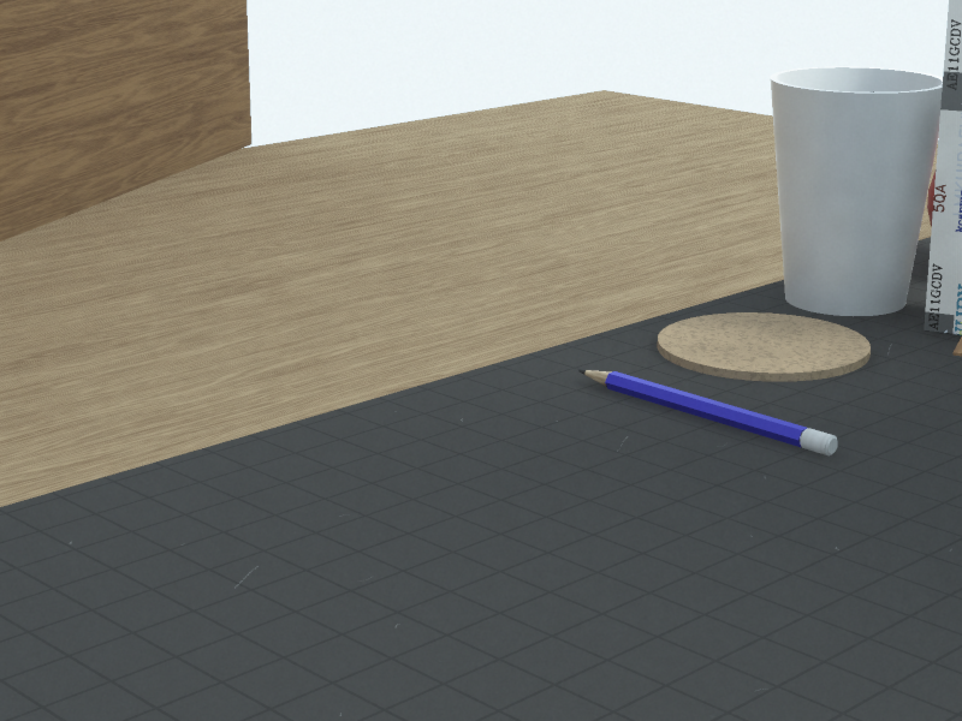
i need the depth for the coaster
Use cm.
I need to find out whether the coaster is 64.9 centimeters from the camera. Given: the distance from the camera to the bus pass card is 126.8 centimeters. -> 85 centimeters.
